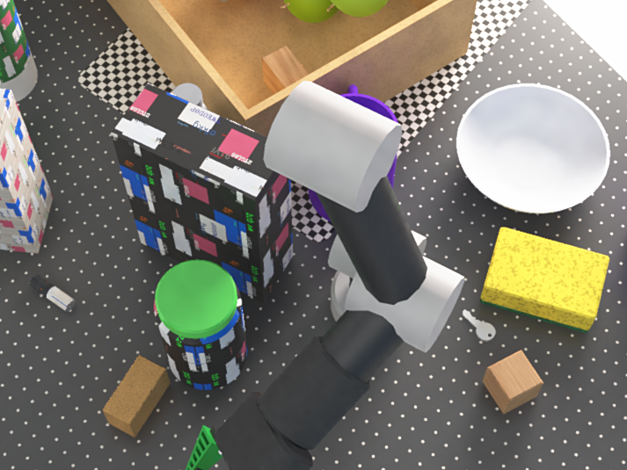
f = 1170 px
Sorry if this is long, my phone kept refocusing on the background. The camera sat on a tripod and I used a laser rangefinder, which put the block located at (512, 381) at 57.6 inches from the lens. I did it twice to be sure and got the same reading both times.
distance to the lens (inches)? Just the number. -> 57.6
